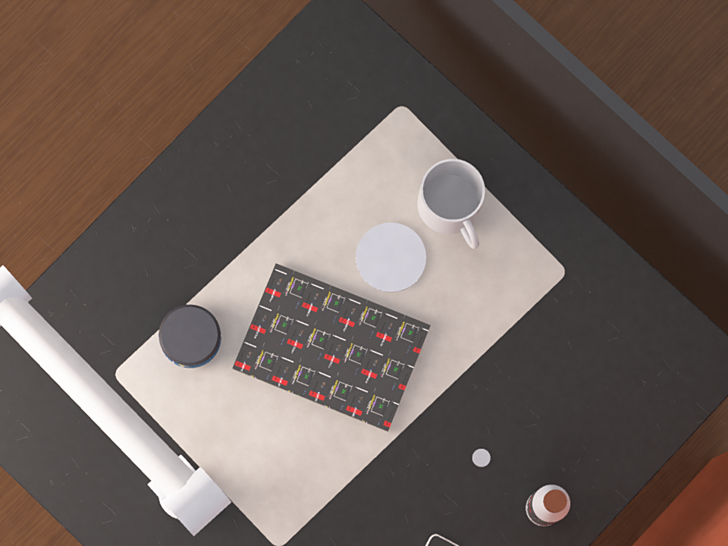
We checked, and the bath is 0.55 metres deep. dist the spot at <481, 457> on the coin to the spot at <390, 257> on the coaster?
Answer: 0.3 metres
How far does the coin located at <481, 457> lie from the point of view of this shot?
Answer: 3.19 metres
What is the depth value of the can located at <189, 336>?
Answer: 3.17 metres
